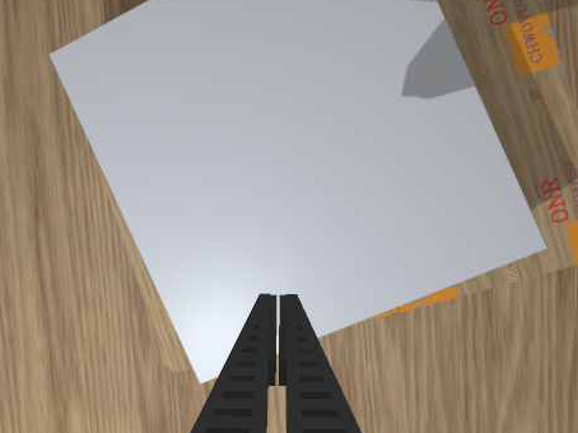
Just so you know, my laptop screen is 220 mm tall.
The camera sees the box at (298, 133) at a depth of 272 mm.
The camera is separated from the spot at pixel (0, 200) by 377 mm.
